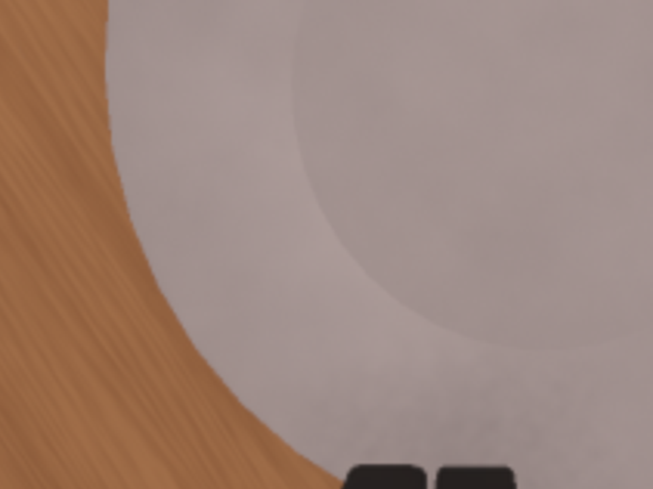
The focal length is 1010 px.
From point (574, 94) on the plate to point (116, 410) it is 19.2cm.
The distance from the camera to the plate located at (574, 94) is 27.7cm.
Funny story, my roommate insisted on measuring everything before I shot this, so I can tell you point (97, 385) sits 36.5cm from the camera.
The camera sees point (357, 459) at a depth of 30.9cm.
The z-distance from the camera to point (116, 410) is 36.3cm.
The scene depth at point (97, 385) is 36.5cm.
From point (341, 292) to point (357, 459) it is 5.1cm.
